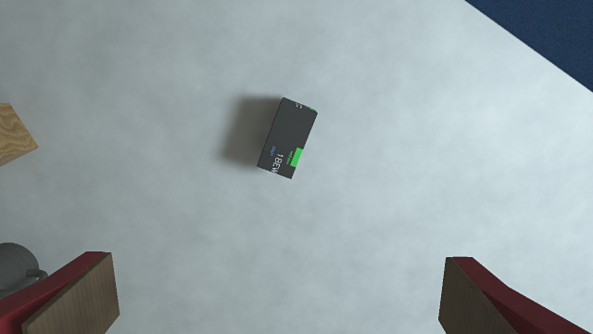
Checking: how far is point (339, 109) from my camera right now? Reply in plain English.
Point (339, 109) sits about 16.8 in away.
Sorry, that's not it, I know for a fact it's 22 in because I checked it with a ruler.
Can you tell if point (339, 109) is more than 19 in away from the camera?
Yes.
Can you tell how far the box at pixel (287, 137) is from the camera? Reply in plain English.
That's 19.6 in.
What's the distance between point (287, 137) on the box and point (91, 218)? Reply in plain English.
It comes to 15.3 in.
